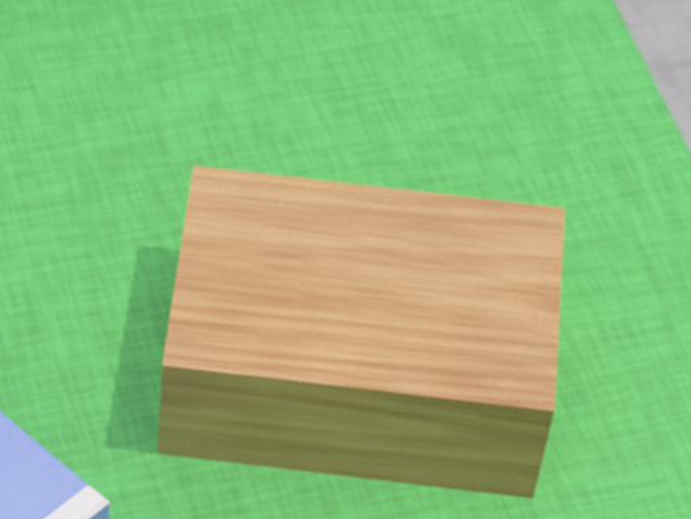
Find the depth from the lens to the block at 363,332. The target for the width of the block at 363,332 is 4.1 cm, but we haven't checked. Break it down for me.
True size ≈ 7.2 cm
Edges: (171, 310), (556, 354)
Size in the image = √((556 − 171)² + (354 − 310)²) = 388 px
Focal length ≈ 2840 px
Distance from the camera = focal length × true size ÷ size in the image = 2840 × 7.2 ÷ 388 = 52.7 cm
